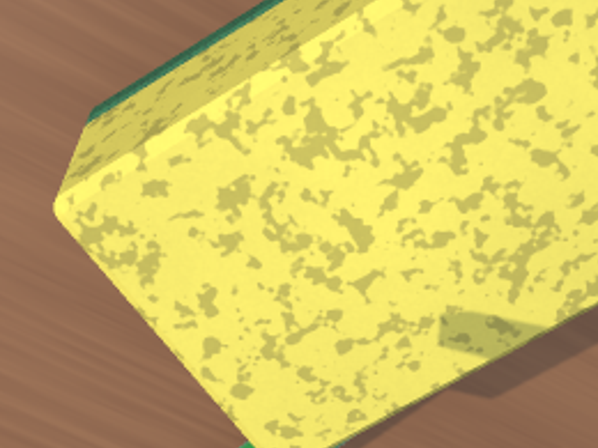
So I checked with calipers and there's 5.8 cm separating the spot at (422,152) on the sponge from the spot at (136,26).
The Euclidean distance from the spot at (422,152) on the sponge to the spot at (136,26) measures 5.8 cm.
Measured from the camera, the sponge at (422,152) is 17.8 cm away.
